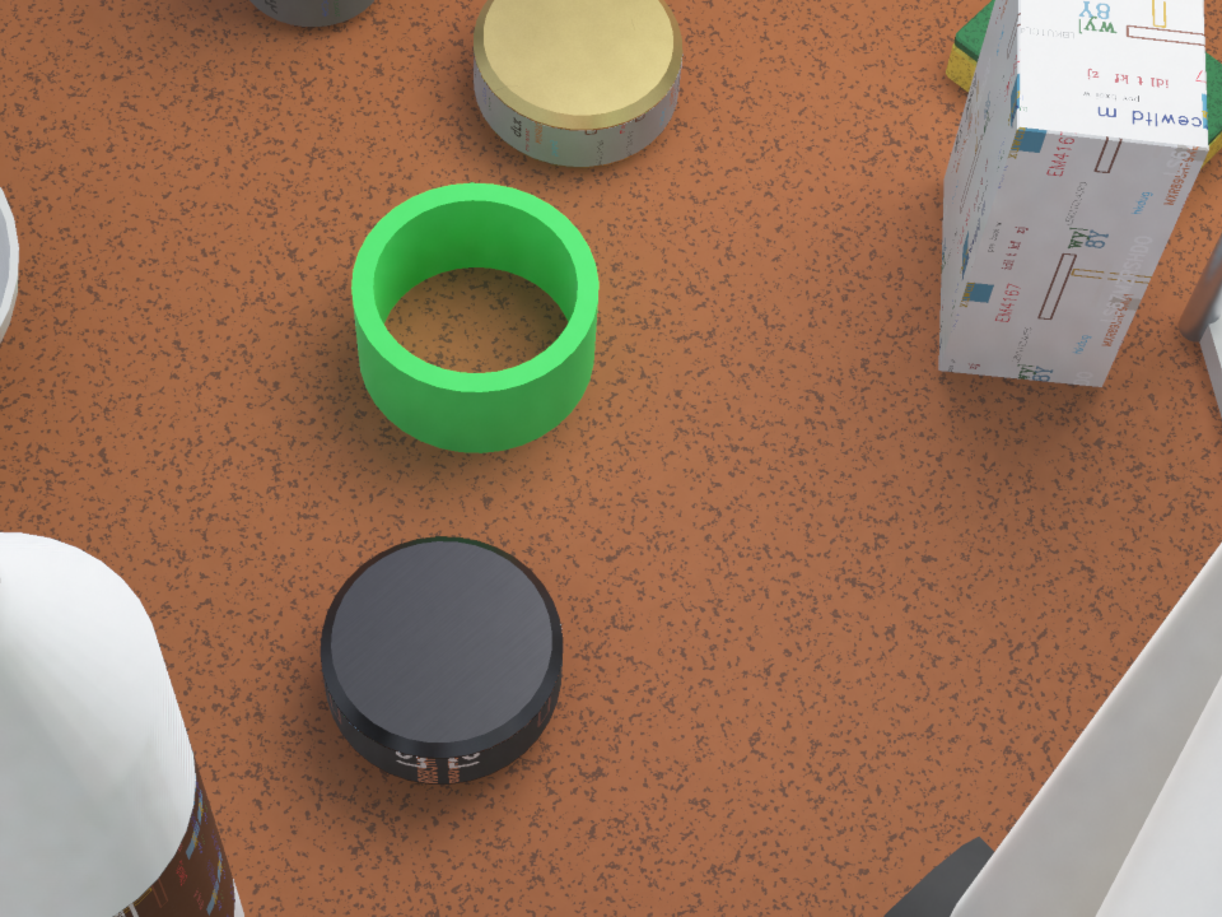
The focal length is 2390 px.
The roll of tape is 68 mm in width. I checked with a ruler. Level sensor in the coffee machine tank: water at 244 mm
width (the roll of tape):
68 mm
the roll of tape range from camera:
720 mm
